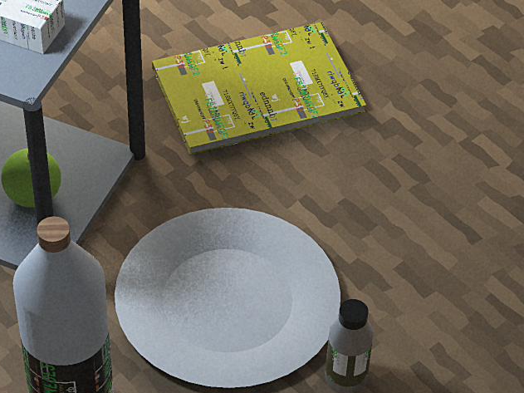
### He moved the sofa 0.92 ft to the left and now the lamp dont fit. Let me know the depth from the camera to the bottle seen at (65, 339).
5.2 ft

